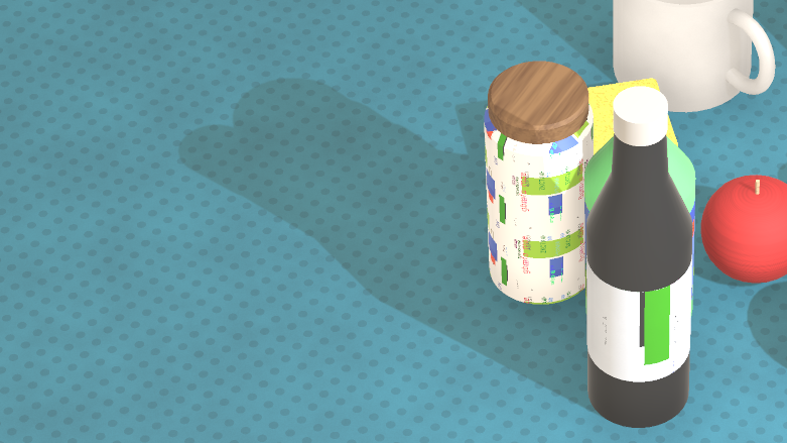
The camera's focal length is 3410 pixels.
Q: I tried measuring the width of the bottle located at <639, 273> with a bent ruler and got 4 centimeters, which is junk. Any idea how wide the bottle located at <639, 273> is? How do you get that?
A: Depth ≈ 192.0 cm
Opposite edges: (586, 256), (691, 256)
Span in the image = 691 - 586 = 105 px
Actual span = depth · span in the image / focal length = 192.0 · 105 / 3410 = 5.9 cm
